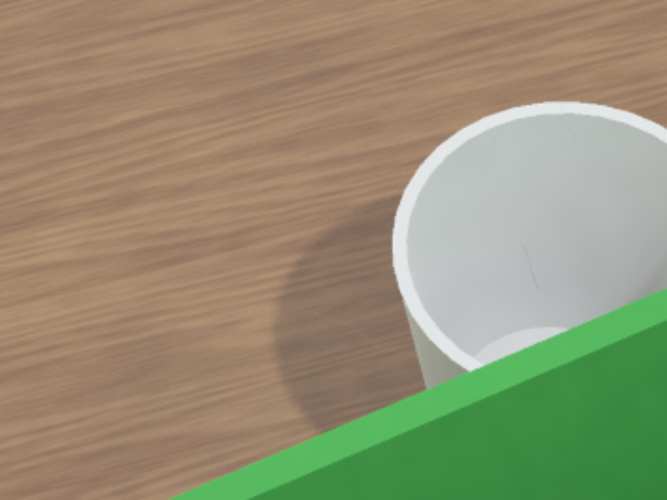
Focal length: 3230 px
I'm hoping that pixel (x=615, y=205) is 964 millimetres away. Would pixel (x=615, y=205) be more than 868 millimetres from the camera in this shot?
No

